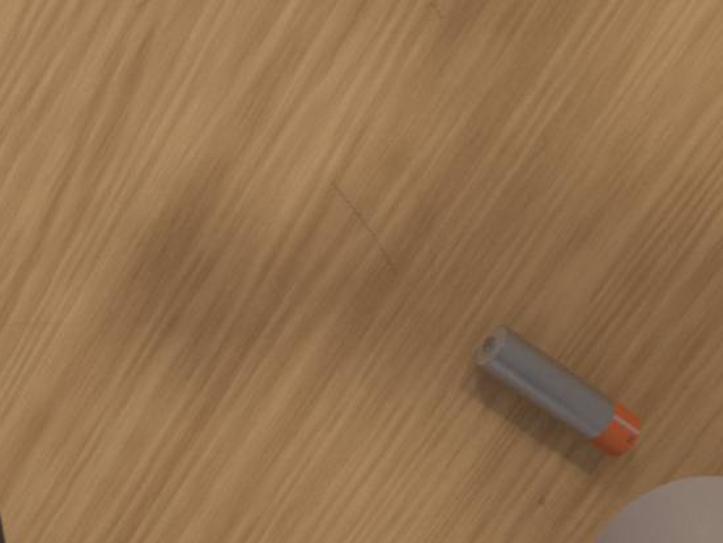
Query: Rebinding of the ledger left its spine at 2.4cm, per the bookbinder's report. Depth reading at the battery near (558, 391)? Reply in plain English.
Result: The distance from the camera to the battery near (558, 391) is 22.7cm.
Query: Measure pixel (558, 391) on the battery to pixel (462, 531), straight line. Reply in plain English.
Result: The segment joining pixel (558, 391) on the battery and pixel (462, 531) has a length of 5.9cm.
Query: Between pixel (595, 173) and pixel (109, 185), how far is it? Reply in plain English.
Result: The vector from pixel (109, 185) to pixel (595, 173) has a length of 13.3cm.
